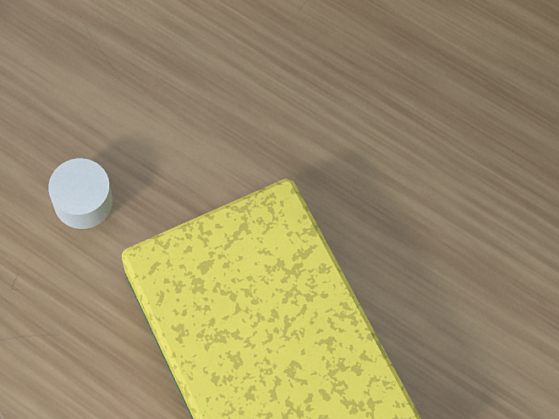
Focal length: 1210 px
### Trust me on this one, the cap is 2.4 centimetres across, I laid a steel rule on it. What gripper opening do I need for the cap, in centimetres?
2.4

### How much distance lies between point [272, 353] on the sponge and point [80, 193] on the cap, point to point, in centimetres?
10.2

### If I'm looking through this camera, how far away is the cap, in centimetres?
48.5

